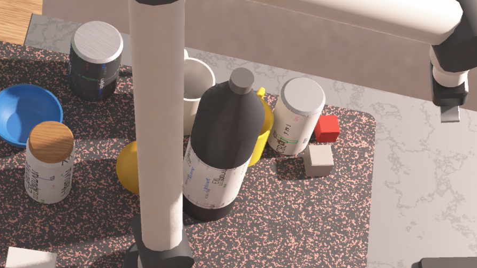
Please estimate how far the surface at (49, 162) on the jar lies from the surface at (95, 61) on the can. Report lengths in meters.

0.19 m

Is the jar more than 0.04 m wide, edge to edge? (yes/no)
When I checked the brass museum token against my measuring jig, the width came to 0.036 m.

yes

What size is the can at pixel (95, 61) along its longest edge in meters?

0.12 m

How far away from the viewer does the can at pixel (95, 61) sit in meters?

1.74 m

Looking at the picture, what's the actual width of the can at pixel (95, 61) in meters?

0.07 m

